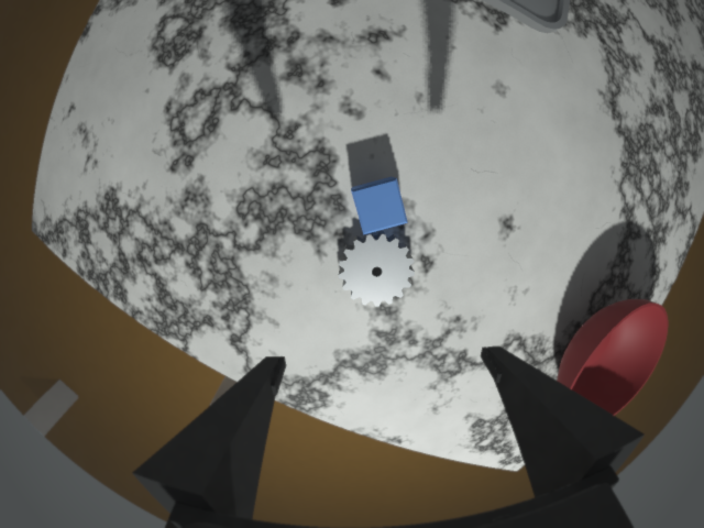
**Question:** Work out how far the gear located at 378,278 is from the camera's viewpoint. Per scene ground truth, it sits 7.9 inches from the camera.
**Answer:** 7.9 inches.

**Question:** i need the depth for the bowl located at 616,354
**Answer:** Approx. 9.1 inches.

